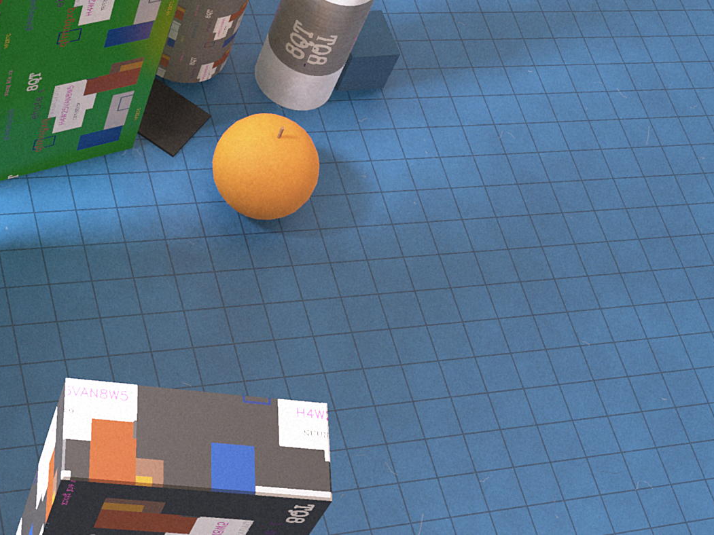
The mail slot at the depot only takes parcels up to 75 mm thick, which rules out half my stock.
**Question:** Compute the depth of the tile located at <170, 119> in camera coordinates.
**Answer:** The depth of the tile located at <170, 119> is 1102 mm.

